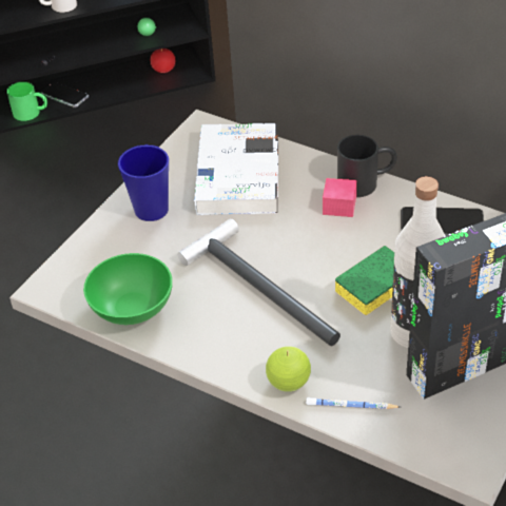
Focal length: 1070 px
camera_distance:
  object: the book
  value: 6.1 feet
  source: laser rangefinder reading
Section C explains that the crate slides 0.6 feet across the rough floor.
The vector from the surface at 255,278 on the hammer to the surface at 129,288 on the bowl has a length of 0.7 feet.
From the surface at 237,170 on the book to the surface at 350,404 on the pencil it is 1.7 feet.
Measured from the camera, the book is 6.1 feet away.
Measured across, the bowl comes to 0.4 feet.
